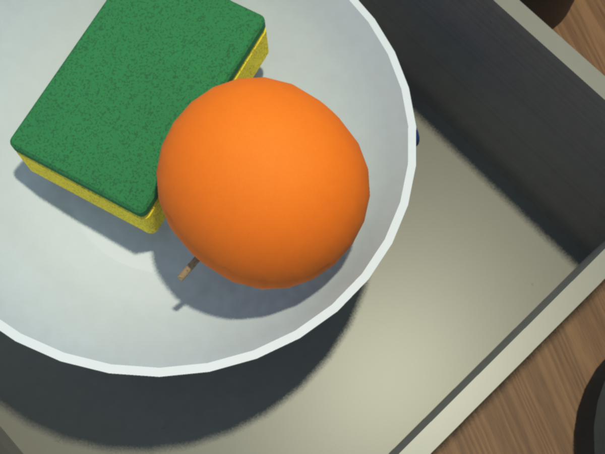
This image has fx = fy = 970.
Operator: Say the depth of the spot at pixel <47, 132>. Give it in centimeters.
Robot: 36.1 cm.
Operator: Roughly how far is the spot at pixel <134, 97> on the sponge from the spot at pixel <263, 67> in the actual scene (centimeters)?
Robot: 7.2 cm.
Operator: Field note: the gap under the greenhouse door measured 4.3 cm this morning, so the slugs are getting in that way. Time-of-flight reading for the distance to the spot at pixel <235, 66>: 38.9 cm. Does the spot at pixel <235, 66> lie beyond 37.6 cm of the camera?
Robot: Yes.
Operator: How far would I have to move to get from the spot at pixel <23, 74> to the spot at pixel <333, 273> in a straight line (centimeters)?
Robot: 16.1 cm.
